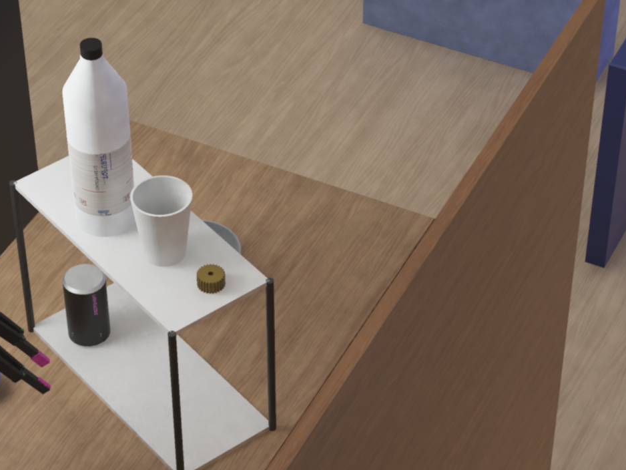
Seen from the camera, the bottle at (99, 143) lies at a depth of 2.92m.
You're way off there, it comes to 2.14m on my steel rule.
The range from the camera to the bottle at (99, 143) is 2.14m.
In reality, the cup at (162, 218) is 0.05m wide.
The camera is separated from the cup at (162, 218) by 2.14m.
